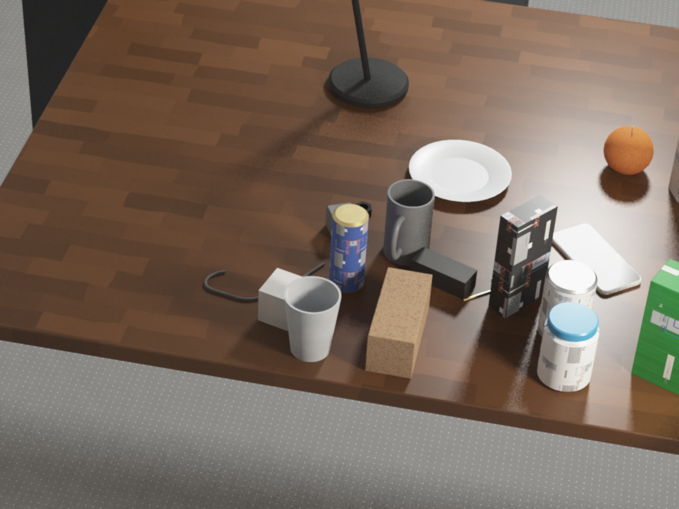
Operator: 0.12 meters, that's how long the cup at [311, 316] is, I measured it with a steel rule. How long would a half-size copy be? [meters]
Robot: 0.06 meters
